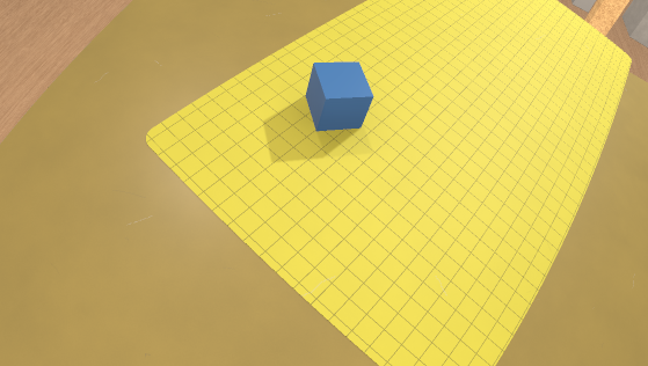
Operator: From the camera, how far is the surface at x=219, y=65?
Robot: 34.4cm
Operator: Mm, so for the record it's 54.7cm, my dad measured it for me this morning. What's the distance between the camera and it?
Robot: 54.7cm
